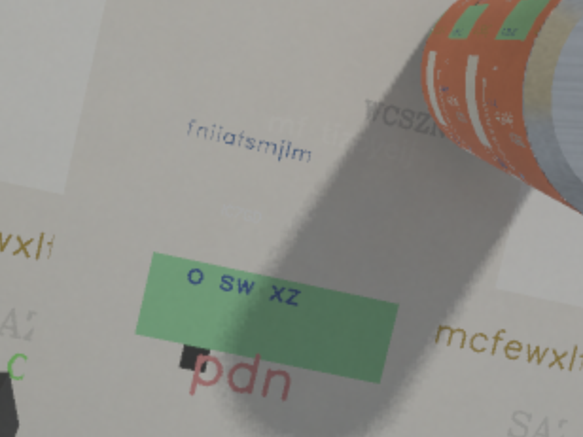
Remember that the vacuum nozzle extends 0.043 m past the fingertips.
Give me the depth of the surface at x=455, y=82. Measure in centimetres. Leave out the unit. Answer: 26.7
